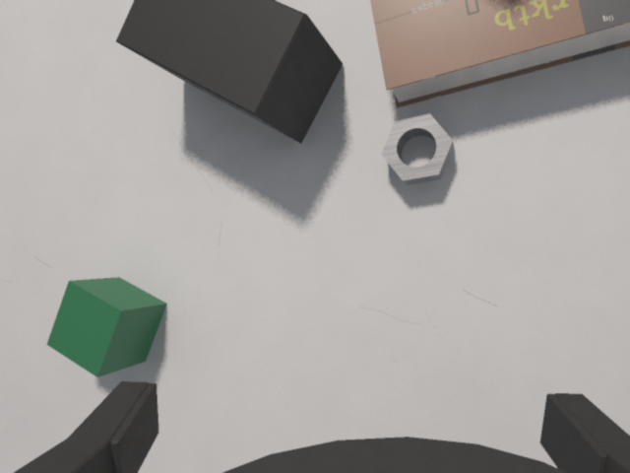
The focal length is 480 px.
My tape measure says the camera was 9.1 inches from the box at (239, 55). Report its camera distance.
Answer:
9.1 inches.
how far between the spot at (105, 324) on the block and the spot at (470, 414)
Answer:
8.3 inches.
